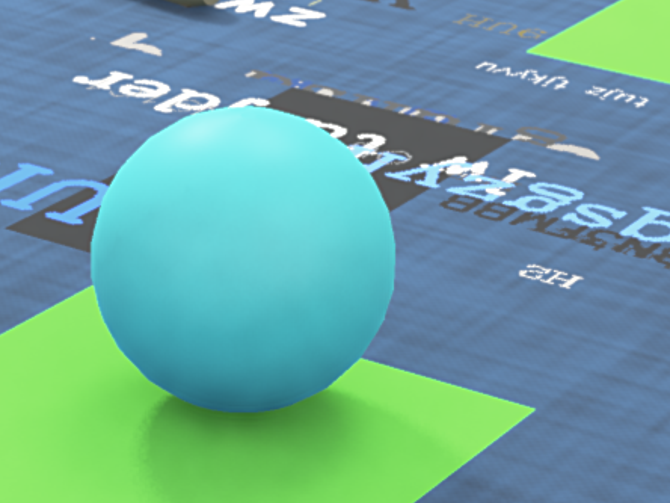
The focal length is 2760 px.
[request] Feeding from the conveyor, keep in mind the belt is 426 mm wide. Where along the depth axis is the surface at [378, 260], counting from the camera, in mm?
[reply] Looks like 440 mm.
